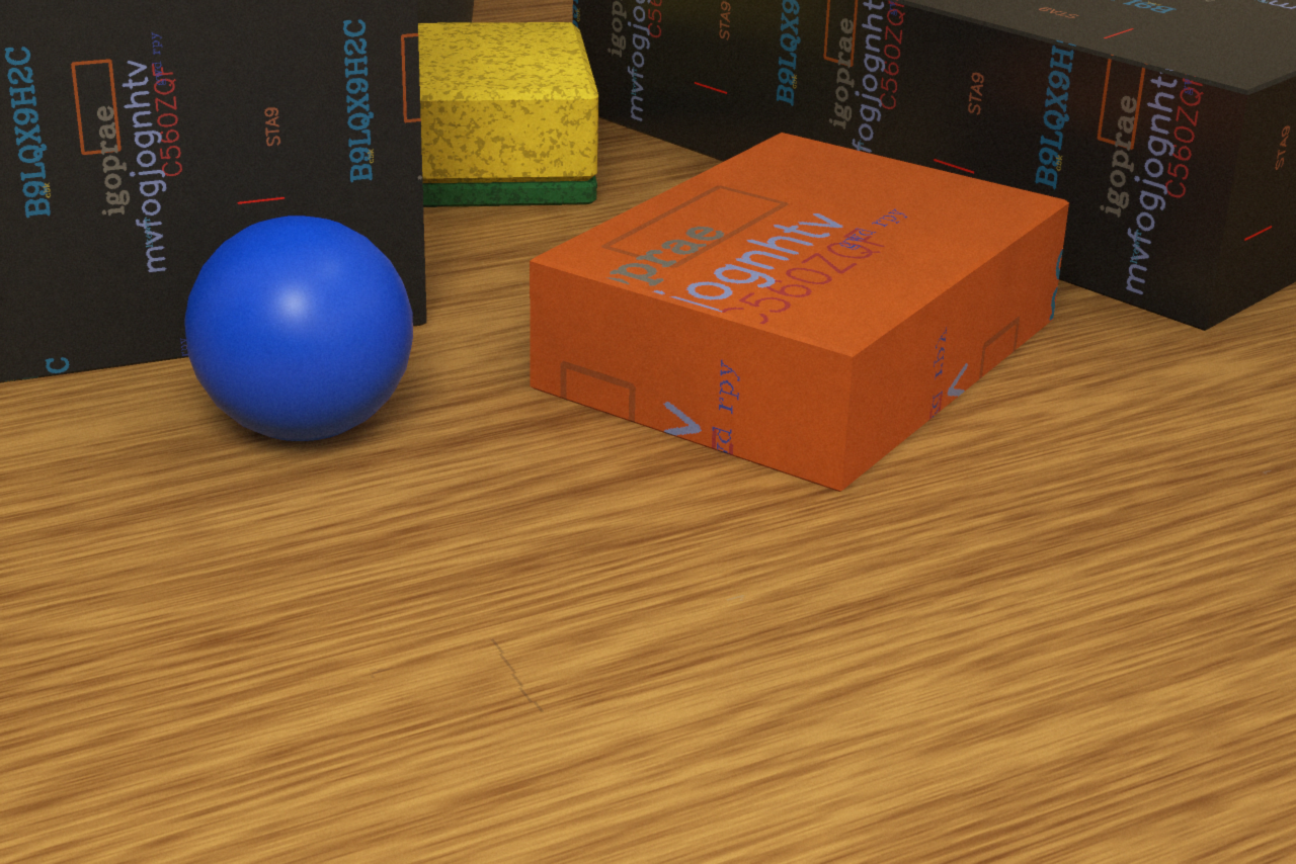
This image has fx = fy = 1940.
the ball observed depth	0.348 m
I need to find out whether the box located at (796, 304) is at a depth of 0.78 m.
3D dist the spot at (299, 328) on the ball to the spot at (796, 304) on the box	0.093 m
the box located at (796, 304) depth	0.366 m
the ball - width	0.042 m
